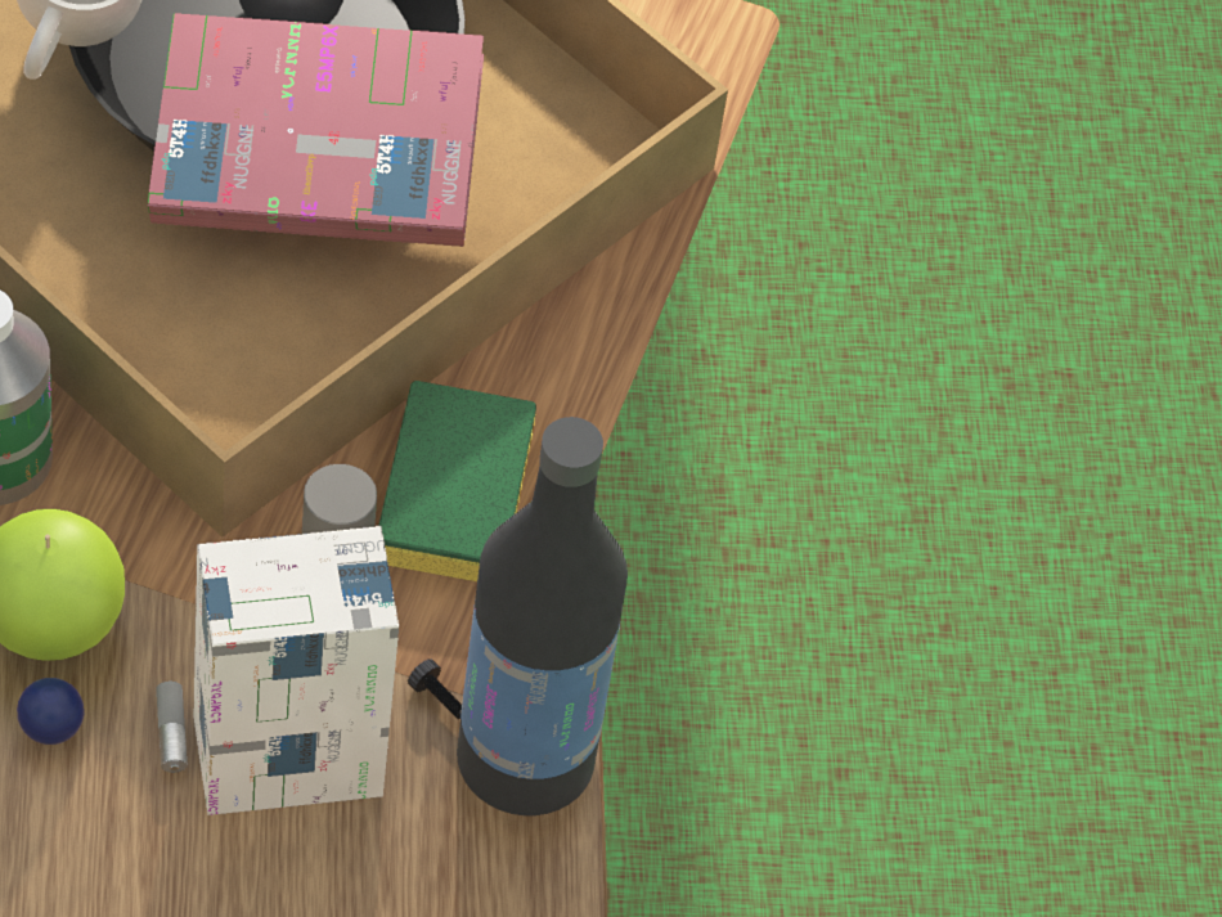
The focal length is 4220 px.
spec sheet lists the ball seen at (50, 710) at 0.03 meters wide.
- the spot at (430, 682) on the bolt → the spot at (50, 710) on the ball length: 0.18 meters.
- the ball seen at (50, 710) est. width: 0.03 meters.
